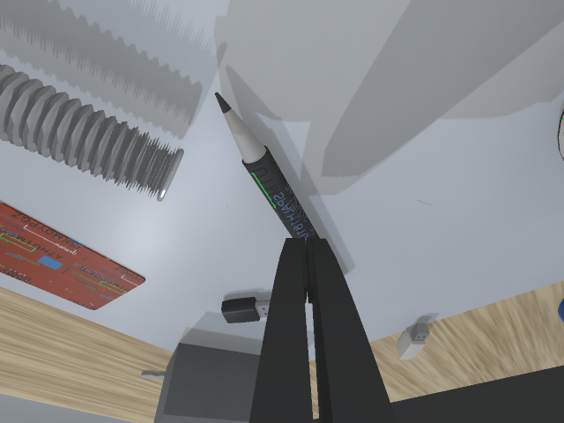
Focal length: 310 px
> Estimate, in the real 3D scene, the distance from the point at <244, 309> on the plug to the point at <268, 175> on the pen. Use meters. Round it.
0.1
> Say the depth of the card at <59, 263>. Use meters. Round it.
0.16
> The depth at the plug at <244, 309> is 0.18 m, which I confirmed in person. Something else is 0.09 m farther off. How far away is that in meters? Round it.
0.27
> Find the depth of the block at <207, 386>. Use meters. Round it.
0.21
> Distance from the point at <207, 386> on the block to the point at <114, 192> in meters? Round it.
0.16
